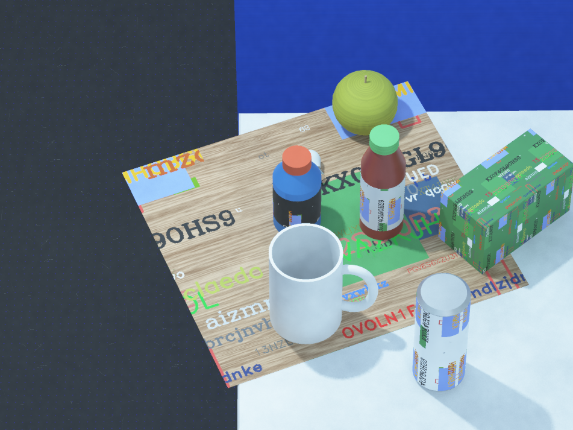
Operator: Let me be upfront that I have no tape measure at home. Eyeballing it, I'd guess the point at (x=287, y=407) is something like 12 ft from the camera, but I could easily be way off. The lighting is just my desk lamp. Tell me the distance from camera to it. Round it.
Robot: I'd estimate 9 ft.
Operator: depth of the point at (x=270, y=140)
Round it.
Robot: 10 ft.
